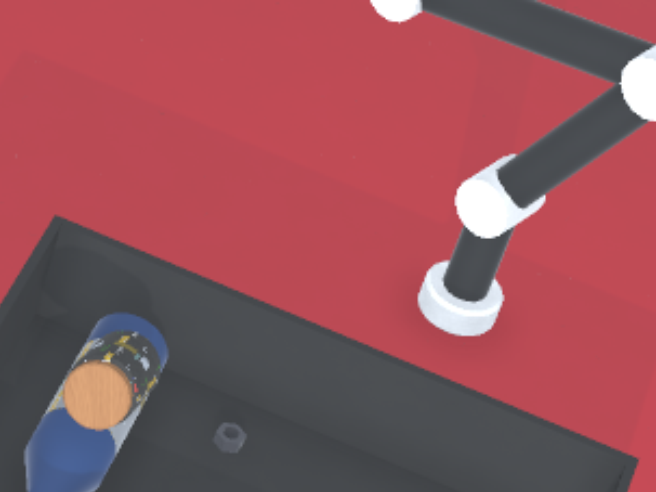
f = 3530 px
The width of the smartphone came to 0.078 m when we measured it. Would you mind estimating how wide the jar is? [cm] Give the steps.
Distance from the camera: about 315.0 cm
Edge pixels: (85, 354), (137, 406)
Apparent size = sqrt((137 - 85)^2 + (406 - 354)^2) = 74 px
Physical size = distance from the camera * apparent size / focal length = 315.0 * 74 / 3530 = 6.6 cm
